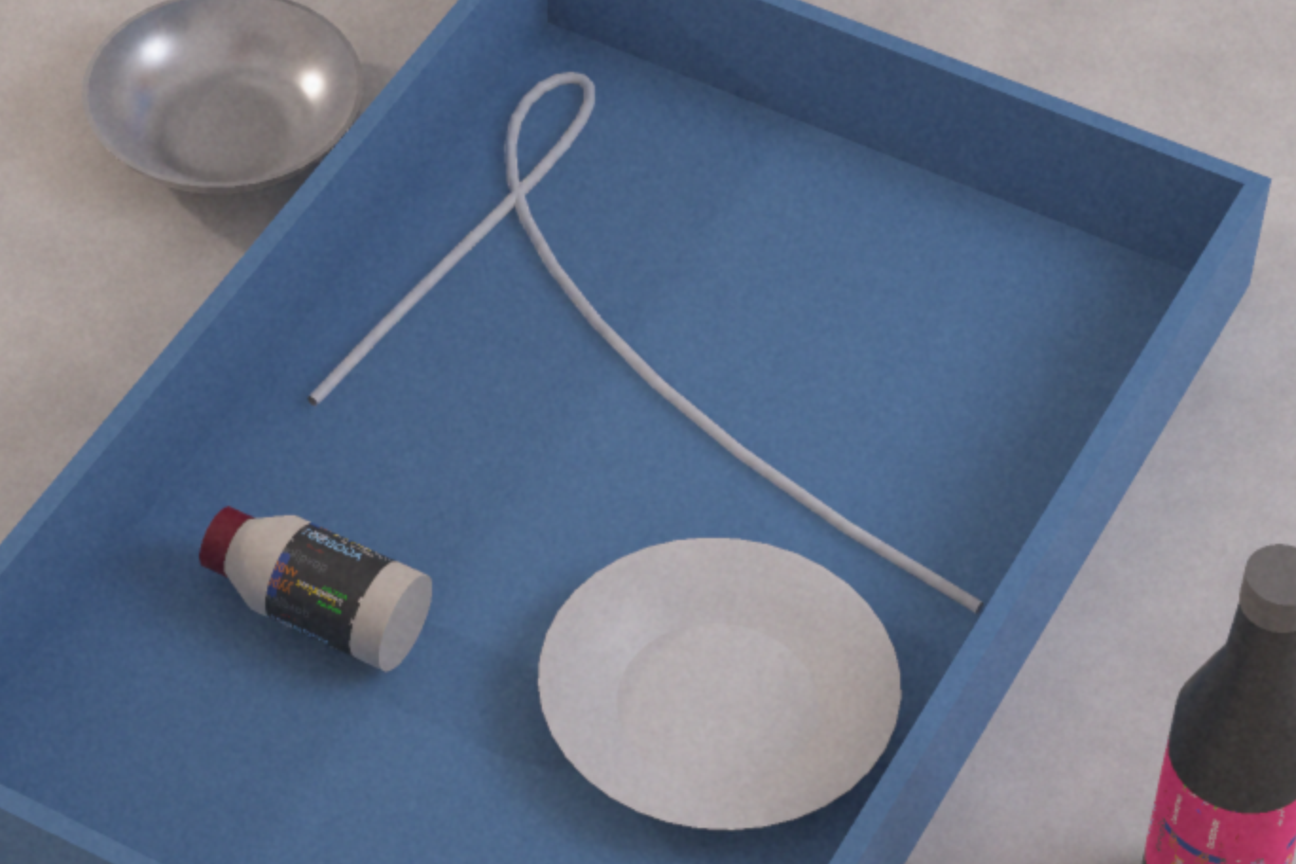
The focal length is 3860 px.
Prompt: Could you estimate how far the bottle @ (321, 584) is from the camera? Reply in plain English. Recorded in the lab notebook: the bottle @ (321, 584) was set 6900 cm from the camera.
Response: 6900 cm can't be right. It looks like about 171 cm.

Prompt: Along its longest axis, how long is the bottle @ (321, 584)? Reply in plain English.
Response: I'd put the bottle @ (321, 584) at 11 cm.

